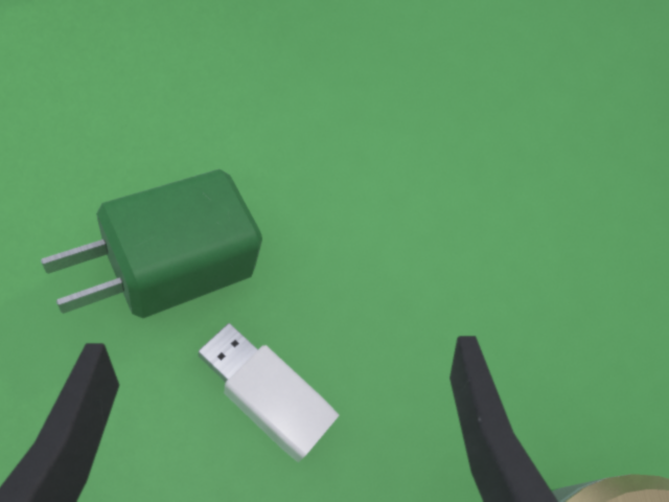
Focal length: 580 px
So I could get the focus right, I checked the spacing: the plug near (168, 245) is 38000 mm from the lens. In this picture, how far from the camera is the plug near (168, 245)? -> About 152 mm, going by the photo. Is 38000 mm a typo?
